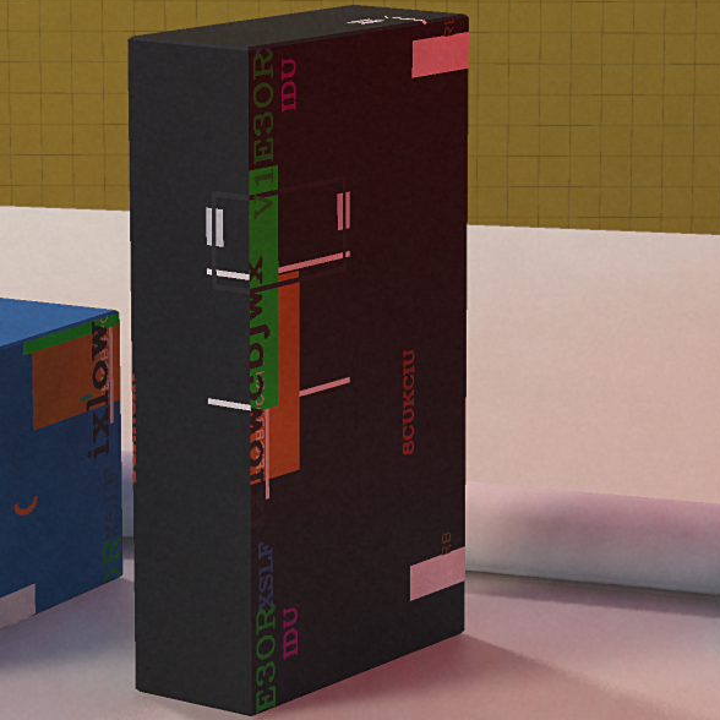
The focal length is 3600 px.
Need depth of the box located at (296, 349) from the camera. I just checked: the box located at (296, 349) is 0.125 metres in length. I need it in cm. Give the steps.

True size: about 12.5 cm (from the question)
Opposite edges: (297, 12), (306, 694)
Size in the image = sqrt((306 - 297)^2 + (694 - 12)^2) = 682 px
Distance = focal length * true size / size in the image = 3600 * 12.5 / 682 = 66.0 cm
